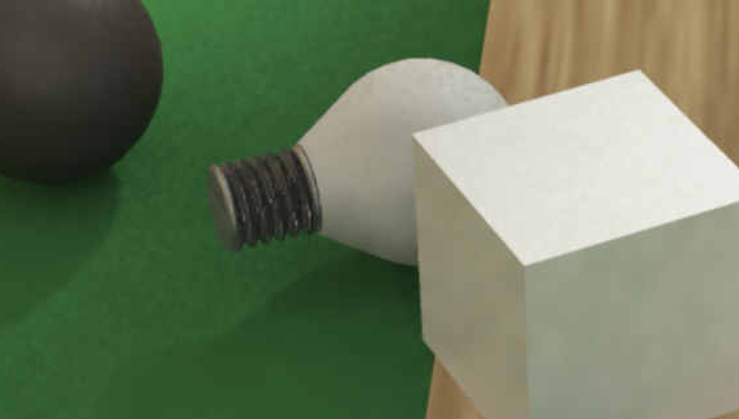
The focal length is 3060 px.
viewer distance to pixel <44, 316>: 569 millimeters
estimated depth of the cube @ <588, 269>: 500 millimeters
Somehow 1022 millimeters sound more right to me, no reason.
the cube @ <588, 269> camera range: 500 millimeters
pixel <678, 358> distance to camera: 519 millimeters
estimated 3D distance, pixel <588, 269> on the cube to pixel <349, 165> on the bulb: 66 millimeters
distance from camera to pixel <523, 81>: 623 millimeters
